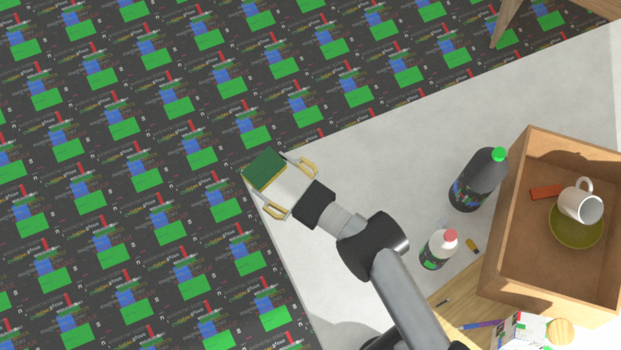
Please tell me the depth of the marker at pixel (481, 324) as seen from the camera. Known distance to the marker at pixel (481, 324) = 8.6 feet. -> 8.6 feet
